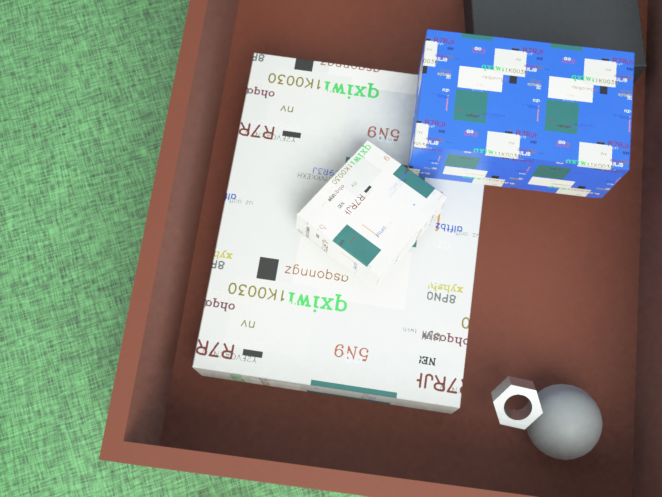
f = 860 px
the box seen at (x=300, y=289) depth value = 66.3cm
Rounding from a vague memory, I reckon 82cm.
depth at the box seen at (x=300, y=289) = 66.3cm
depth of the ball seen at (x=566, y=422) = 62.9cm
